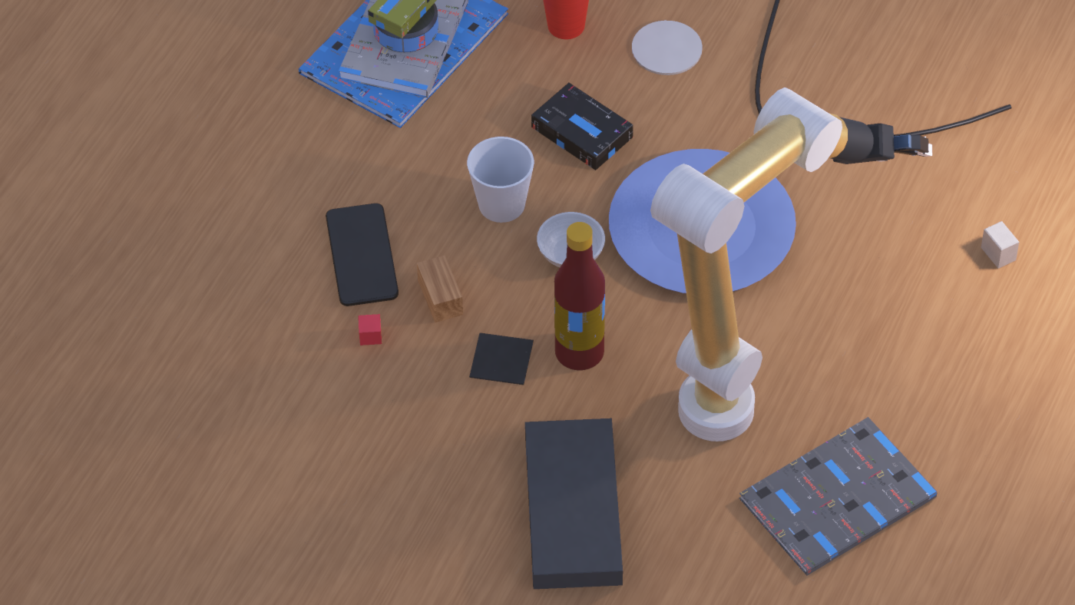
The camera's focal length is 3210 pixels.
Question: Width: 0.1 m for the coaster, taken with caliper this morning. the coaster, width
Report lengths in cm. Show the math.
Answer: Actual size = 10.0 cm (from the question)
So the width is 10.0 cm.
